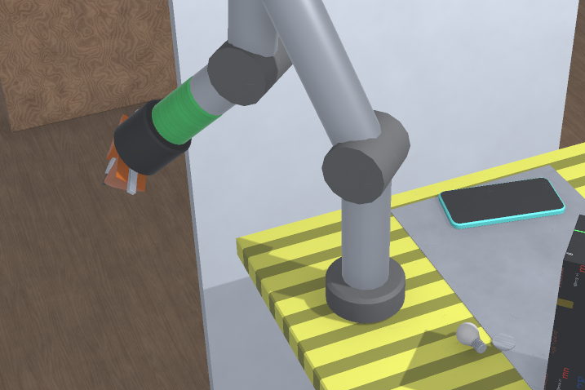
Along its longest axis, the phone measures 144 millimetres.
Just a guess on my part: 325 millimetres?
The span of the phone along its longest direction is 144 millimetres.
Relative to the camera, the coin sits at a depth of 1166 millimetres.
